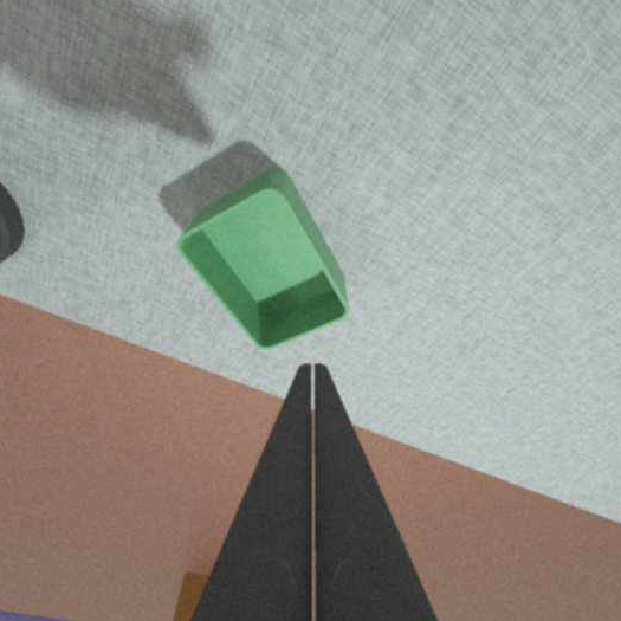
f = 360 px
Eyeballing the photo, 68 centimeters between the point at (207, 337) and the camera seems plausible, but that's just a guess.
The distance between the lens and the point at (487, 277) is 29.8 centimeters.
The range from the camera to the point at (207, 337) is 34 centimeters.
